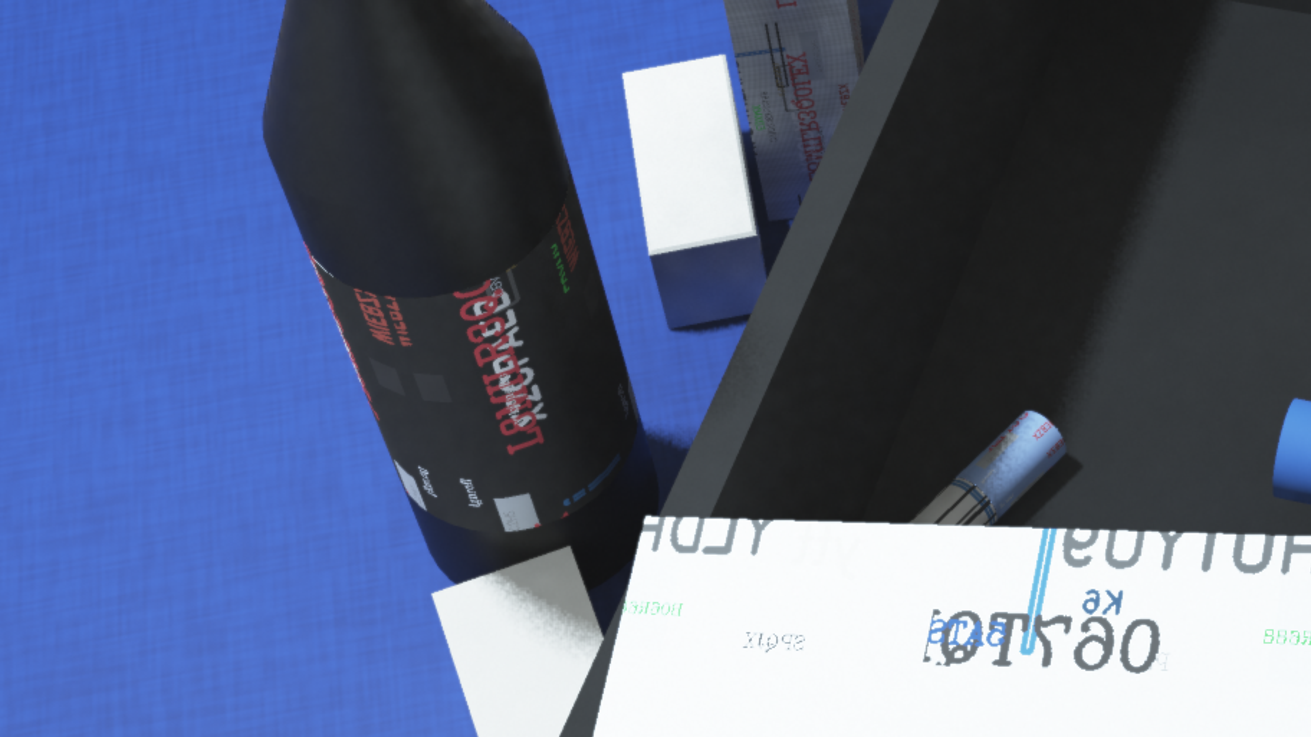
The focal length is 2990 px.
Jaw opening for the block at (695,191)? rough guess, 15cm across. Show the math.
Distance ≈ 96.7 cm
Edges: (641, 201), (749, 182)
Apparent span = √((749 − 641)² + (201 − 182)²) = 110 px
Actual span = distance × apparent span ÷ focal length = 96.7 × 110 ÷ 2990 = 3.6 cm
